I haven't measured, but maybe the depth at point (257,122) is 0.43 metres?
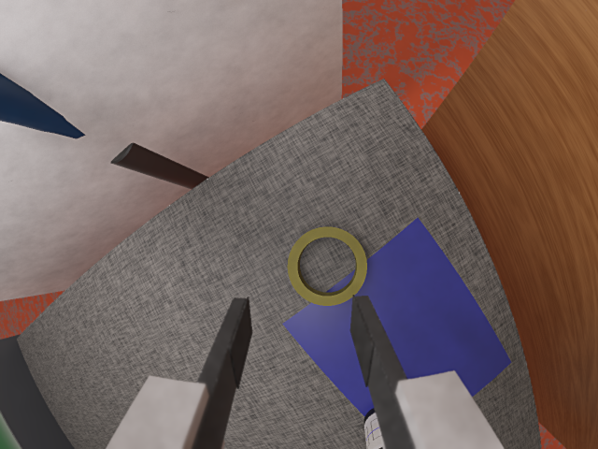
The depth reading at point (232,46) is 0.33 metres.
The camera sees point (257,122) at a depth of 0.59 metres.
